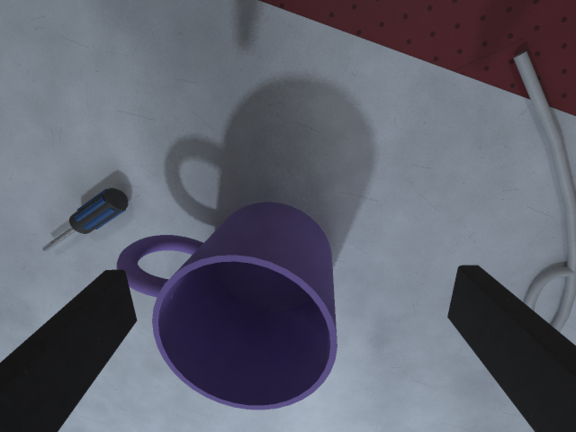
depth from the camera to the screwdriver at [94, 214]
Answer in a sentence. Measured from the camera, the screwdriver at [94, 214] is 194 mm away.
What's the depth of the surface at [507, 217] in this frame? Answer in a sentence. The surface at [507, 217] has a depth from the camera of 181 mm.
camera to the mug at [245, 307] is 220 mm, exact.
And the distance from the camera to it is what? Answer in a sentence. Measured from the camera, the mug at [245, 307] is 220 mm away.
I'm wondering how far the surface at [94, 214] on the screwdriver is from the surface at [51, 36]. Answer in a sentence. From the surface at [94, 214] on the screwdriver to the surface at [51, 36] it is 114 mm.
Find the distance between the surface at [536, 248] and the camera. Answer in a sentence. In camera coordinates, the surface at [536, 248] has a depth of 189 mm.
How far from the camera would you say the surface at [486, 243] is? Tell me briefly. The surface at [486, 243] is at a depth of 192 mm.
